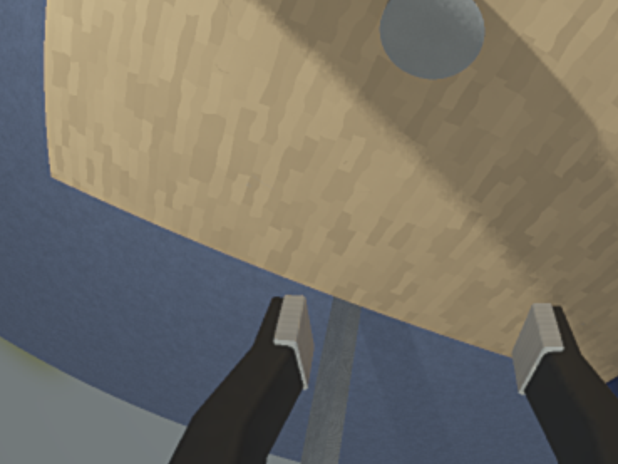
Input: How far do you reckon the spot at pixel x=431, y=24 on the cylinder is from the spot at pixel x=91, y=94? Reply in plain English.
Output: The segment joining the spot at pixel x=431, y=24 on the cylinder and the spot at pixel x=91, y=94 has a length of 10.7 inches.
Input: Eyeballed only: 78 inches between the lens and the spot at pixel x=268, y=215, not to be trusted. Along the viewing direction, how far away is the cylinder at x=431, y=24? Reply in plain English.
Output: The depth of the cylinder at x=431, y=24 is 6.4 inches.
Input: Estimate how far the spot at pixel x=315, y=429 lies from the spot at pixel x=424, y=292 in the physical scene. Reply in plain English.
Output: The Euclidean distance from the spot at pixel x=424, y=292 to the spot at pixel x=315, y=429 measures 36 inches.
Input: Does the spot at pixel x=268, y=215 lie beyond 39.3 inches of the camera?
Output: no
